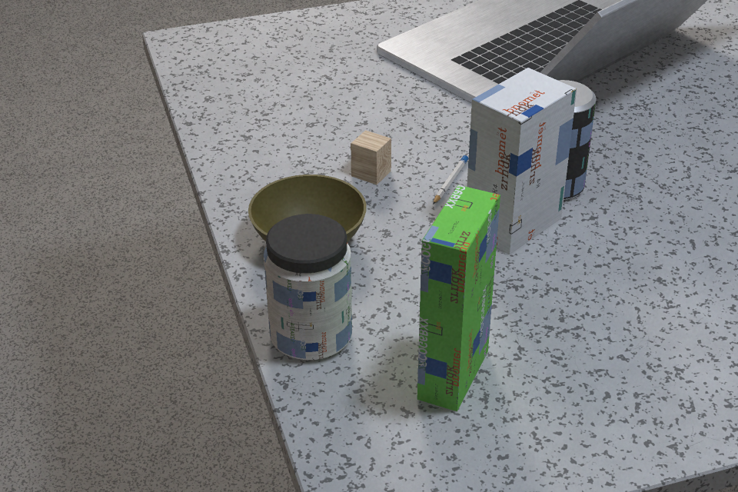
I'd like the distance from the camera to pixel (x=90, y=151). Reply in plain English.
It's about 264.6cm away.
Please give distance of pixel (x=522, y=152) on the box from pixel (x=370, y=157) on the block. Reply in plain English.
Close to 21.9cm.
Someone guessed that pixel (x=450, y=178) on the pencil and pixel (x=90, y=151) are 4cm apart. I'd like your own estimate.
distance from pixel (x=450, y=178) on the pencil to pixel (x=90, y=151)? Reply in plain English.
I'd say 151.6cm.
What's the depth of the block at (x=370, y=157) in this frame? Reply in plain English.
130.9cm.
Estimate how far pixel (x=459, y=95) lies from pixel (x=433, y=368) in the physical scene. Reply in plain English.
Around 55cm, point to point.
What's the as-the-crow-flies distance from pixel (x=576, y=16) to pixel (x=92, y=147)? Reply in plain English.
roughly 139cm
